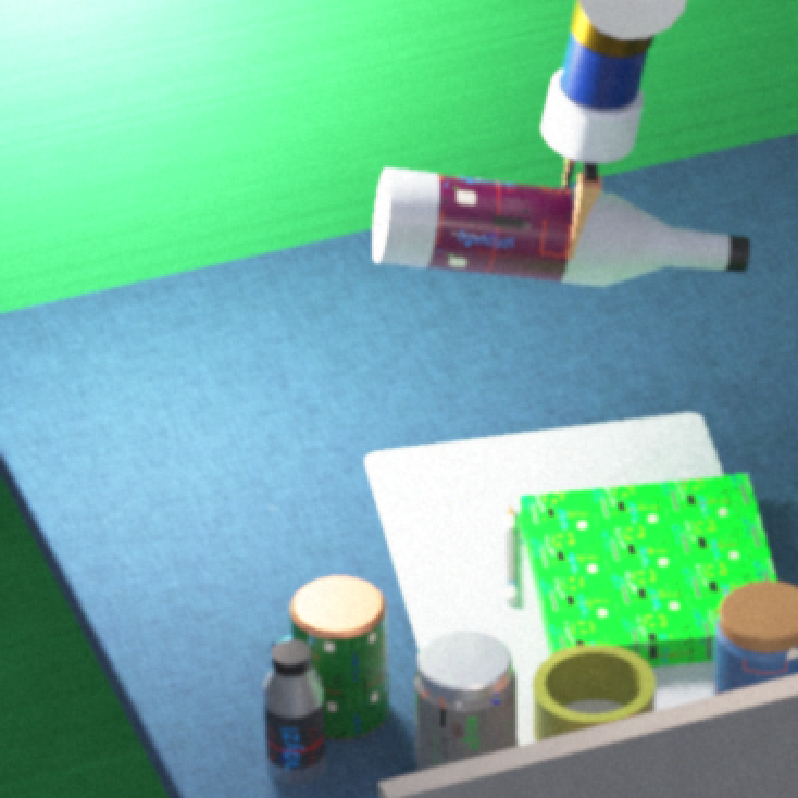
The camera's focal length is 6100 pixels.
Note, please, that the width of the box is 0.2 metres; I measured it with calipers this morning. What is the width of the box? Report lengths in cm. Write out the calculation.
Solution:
Physical span = 20.0 cm (given)
There's nothing to calculate: the width is 20.0 cm.
